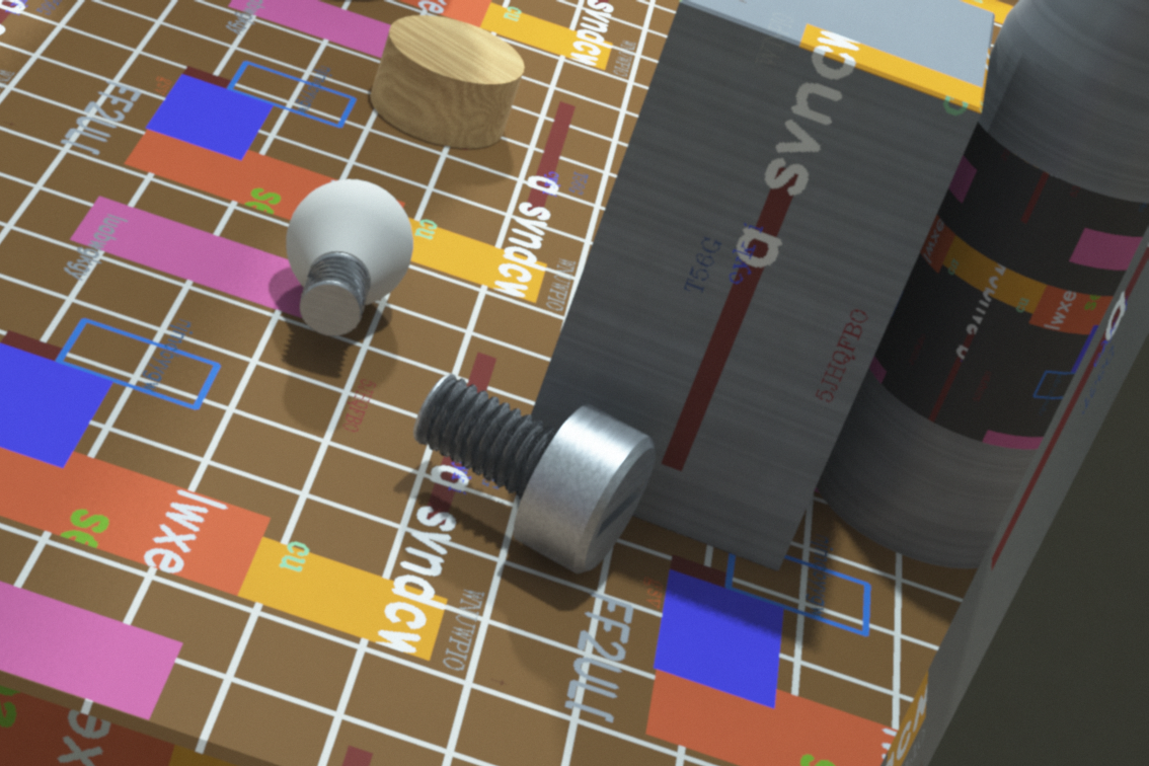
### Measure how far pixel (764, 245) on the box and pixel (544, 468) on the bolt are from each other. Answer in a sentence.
Pixel (764, 245) on the box and pixel (544, 468) on the bolt are 0.075 m apart.

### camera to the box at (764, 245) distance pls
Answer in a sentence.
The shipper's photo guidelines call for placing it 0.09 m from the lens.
The camera sees the box at (764, 245) at a depth of 0.595 m.

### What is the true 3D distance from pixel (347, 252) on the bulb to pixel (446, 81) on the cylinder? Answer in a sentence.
The distance from pixel (347, 252) on the bulb to pixel (446, 81) on the cylinder is 0.133 m.

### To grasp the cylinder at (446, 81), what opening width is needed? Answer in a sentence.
The physical width of the cylinder at (446, 81) comes out to 0.044 m.

